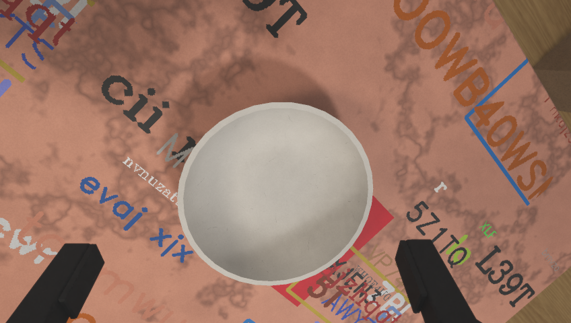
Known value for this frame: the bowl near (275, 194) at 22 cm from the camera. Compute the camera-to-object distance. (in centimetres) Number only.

22

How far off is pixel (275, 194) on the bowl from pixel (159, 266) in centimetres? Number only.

9

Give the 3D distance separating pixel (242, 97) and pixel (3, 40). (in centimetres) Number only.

12.3

